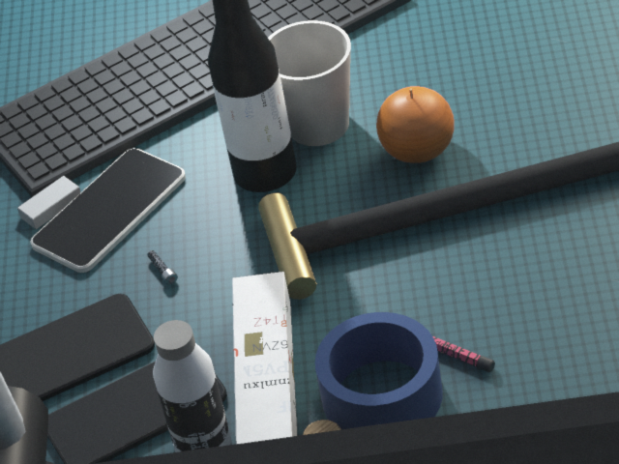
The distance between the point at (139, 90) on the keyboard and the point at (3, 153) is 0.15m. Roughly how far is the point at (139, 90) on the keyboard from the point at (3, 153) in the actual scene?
0.15m
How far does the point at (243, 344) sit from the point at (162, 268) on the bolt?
about 0.16m
